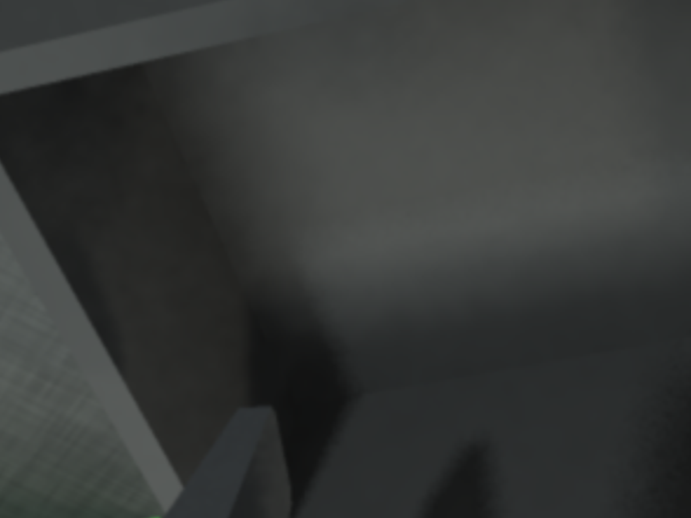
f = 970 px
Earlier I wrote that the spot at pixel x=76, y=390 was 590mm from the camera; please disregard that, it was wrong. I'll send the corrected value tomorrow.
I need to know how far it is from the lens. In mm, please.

168

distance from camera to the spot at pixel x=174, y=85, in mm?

129

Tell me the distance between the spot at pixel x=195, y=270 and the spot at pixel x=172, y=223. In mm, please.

8

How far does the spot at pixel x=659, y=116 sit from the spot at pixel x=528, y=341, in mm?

42

